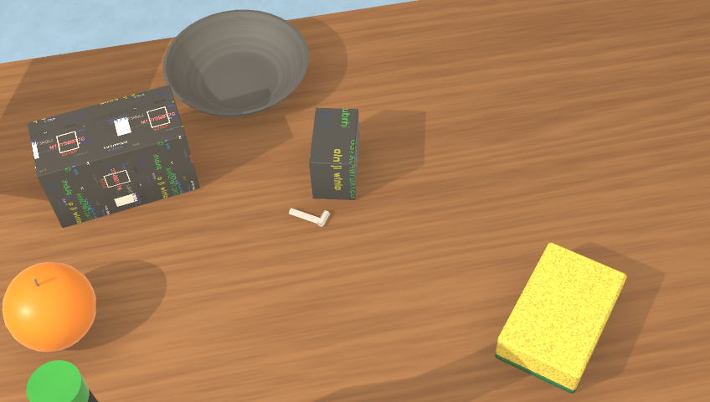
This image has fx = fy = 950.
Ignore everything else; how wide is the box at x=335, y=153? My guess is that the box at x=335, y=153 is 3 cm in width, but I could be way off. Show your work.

Distance from the camera ≈ 84.5 cm
Edge pixels: (311, 152), (359, 154)
Size in pixels = √((359 − 311)² + (154 − 152)²) = 48 px
Real size = distance from the camera × size in pixels ÷ focal length = 84.5 × 48 ÷ 950 = 4.3 cm
